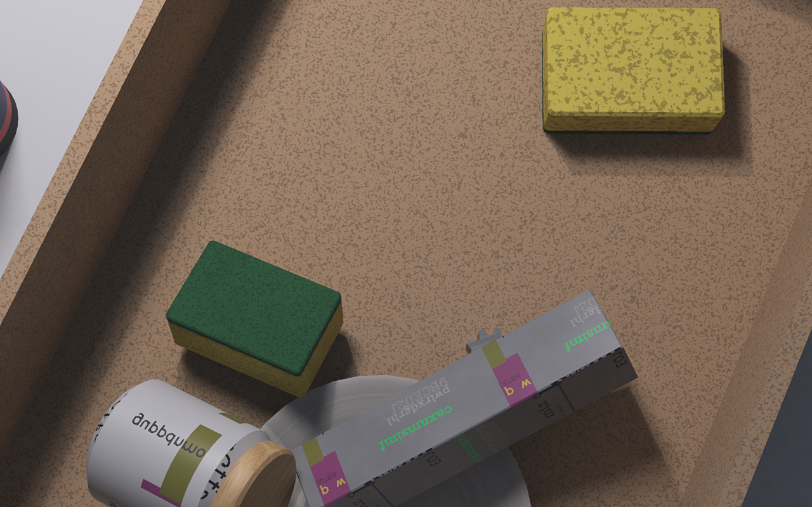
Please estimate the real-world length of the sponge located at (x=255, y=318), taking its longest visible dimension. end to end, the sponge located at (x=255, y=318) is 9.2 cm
9.2 cm
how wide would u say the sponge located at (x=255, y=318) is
About 6.5 cm
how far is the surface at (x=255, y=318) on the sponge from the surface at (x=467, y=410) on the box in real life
About 13.3 cm
